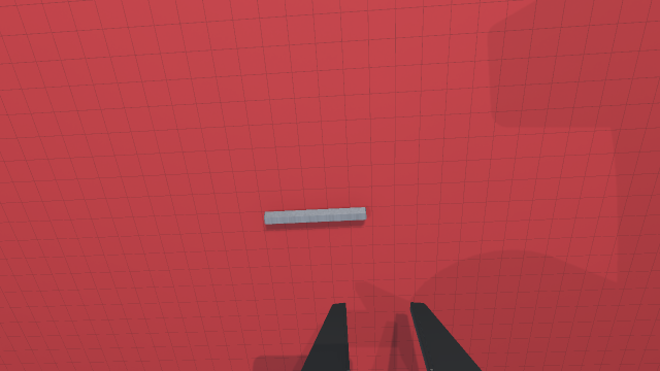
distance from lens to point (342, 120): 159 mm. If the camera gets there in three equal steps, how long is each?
53 mm
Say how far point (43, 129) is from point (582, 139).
227 mm
